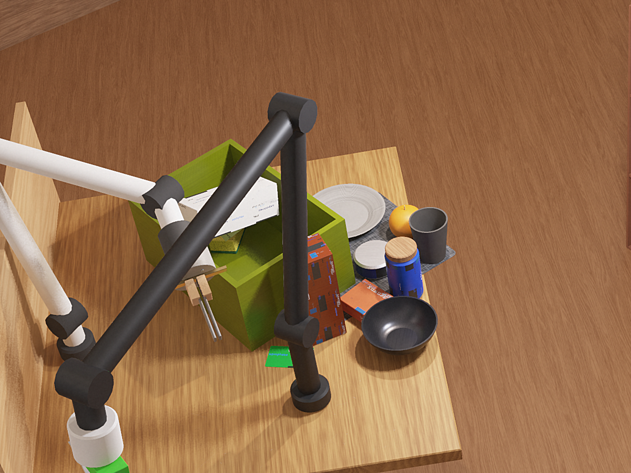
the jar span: 0.11 m
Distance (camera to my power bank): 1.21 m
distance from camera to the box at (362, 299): 2.59 m
